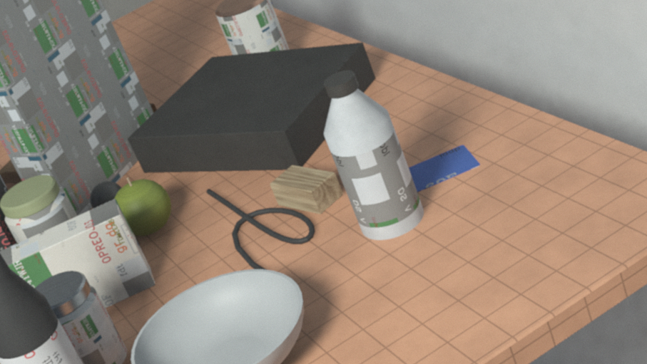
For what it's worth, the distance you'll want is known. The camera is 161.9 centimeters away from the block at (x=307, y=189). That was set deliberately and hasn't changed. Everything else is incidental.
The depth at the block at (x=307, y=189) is 161.9 centimeters.
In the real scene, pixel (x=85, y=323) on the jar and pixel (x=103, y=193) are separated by 42 centimeters, point to point.
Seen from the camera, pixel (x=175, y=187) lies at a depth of 185.1 centimeters.
